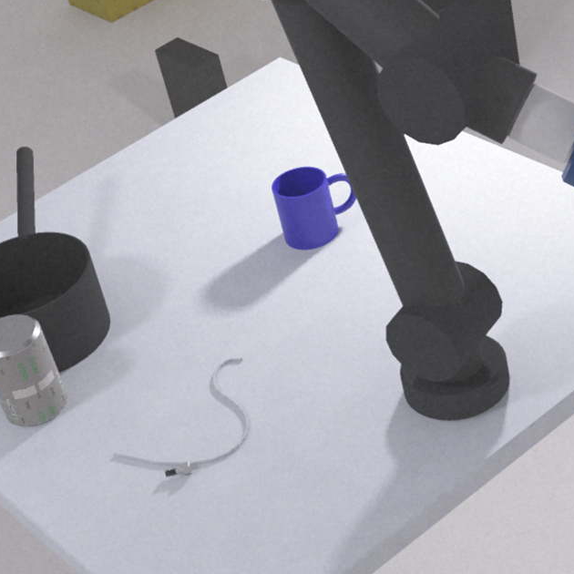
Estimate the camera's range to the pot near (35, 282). 1.97 metres
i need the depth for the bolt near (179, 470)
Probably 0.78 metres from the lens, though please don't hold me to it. 1.65 metres
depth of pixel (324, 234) 1.94 metres
